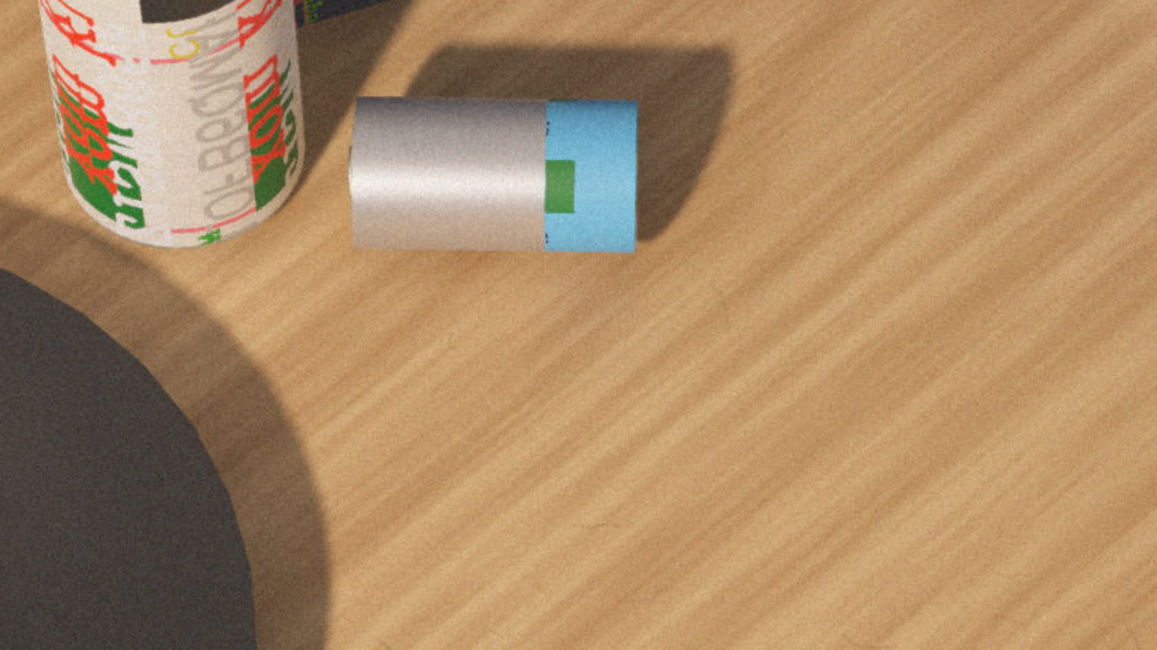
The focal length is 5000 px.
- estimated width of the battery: 1.3 inches
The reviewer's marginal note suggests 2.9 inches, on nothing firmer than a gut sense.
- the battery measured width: 1.3 inches
